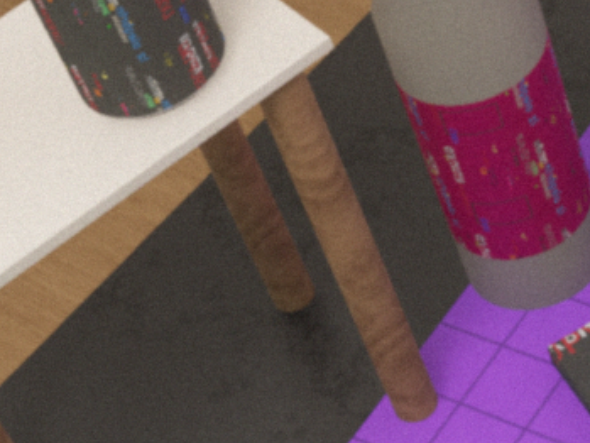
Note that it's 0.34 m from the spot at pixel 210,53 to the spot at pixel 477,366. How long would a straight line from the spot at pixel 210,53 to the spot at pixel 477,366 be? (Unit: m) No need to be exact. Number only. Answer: 0.34
